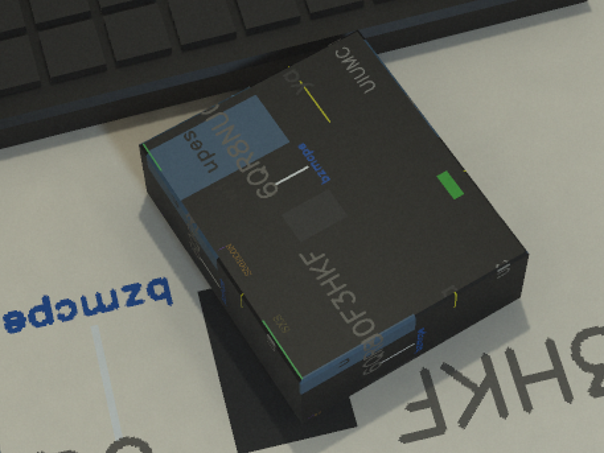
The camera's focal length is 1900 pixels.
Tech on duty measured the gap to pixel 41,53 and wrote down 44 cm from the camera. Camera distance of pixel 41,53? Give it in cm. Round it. 44 cm, as you mentioned.
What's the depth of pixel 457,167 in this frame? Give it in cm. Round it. 41 cm from the camera.
